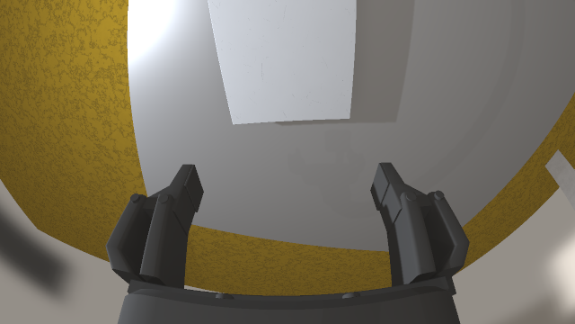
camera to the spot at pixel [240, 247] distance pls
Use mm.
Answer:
2539 mm
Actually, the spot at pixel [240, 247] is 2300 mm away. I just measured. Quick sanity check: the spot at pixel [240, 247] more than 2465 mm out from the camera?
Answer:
Nope
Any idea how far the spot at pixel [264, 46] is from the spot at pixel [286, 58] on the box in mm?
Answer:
32 mm
